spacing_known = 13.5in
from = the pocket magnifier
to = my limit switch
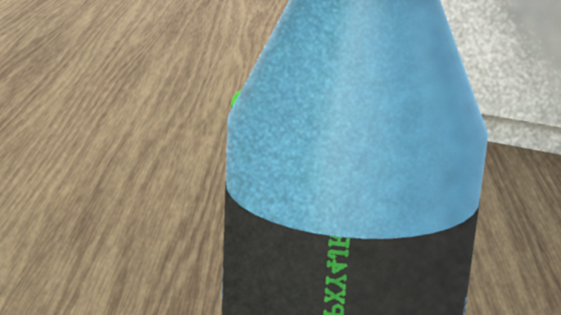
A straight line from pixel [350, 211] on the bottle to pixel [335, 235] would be 0.2in long.
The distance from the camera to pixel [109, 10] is 29.6in.
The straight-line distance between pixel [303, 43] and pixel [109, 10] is 23.3in.
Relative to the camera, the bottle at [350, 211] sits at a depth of 7in.
